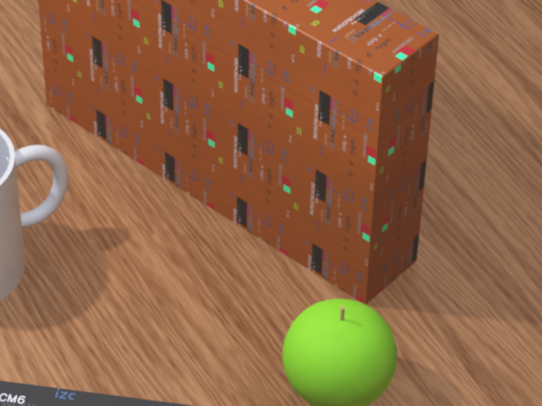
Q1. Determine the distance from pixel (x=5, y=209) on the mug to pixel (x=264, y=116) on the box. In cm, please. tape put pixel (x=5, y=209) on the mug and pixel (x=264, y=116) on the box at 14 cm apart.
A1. 14 cm

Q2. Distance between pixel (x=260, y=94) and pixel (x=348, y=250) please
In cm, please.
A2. I get 9.4 cm.

